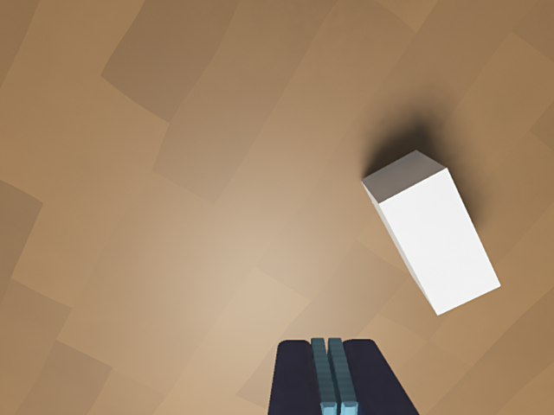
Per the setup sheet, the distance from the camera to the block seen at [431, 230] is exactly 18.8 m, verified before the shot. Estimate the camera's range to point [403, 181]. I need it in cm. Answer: 19.1cm
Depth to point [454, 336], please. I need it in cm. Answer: 25.7cm
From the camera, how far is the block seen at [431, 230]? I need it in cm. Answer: I think there's been a mix-up: it looks like 18.8cm, not 18.8 m.
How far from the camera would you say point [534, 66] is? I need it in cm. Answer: 20.3cm
